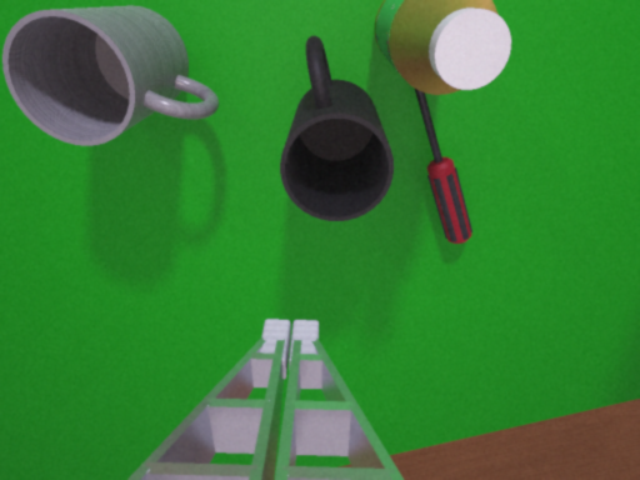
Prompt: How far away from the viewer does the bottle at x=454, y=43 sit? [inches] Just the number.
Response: 6.9

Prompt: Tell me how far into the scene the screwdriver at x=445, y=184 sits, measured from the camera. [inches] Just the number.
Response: 14

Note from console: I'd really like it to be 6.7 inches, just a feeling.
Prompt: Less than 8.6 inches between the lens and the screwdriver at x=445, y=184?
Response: no

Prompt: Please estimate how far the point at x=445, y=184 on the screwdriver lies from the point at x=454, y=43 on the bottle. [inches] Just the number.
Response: 7.4

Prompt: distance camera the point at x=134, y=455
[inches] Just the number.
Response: 22.5

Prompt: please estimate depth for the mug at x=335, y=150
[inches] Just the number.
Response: 14.2

